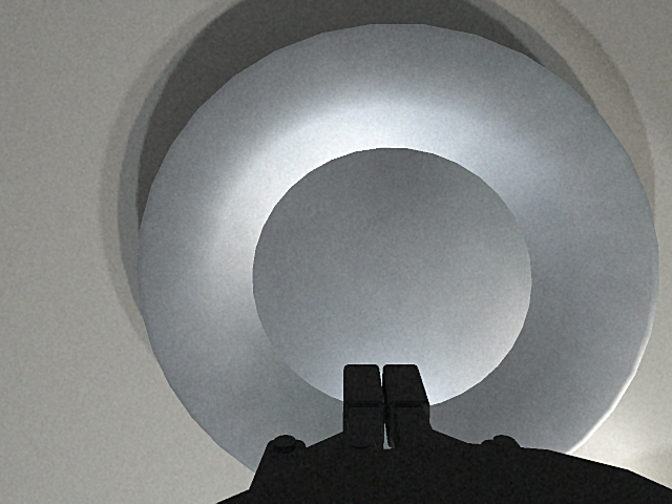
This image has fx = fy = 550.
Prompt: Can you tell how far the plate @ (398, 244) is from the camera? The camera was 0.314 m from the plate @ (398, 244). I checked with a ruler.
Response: The camera is 0.314 m from the plate @ (398, 244).

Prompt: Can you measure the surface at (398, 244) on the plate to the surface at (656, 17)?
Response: It comes to 0.174 m.

